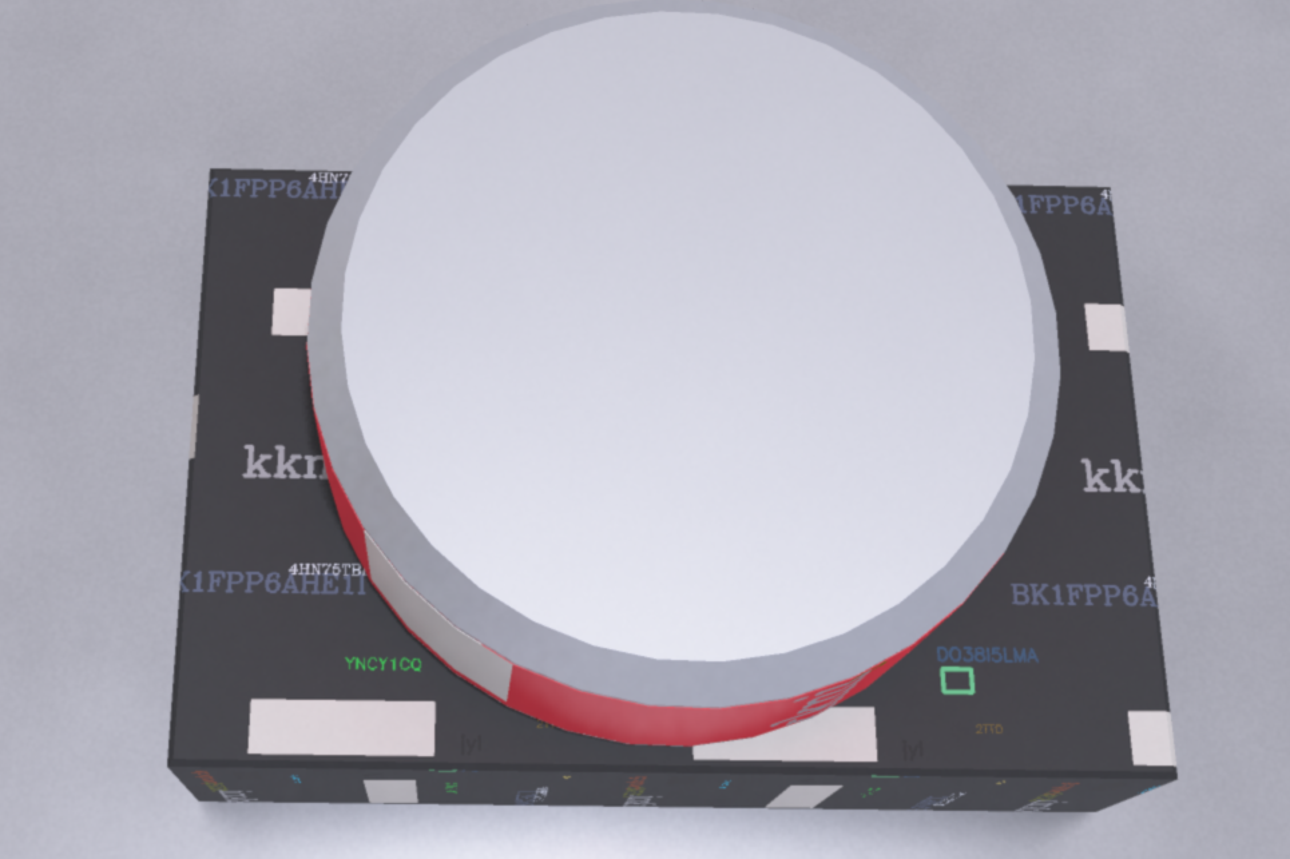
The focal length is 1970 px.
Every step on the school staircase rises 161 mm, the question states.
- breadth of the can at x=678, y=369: 86 mm
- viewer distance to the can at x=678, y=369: 216 mm
